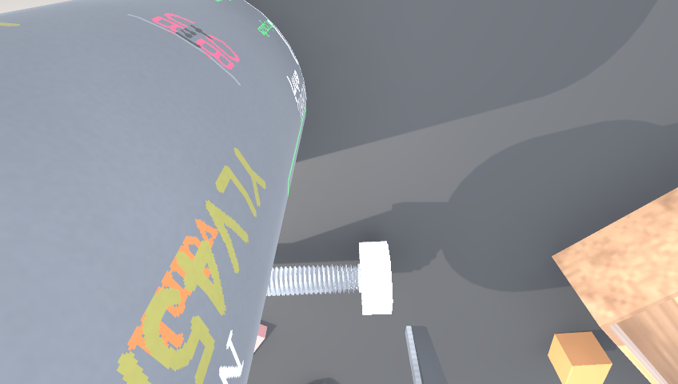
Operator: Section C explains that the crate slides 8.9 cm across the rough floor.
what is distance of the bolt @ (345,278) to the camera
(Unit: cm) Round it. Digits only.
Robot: 15
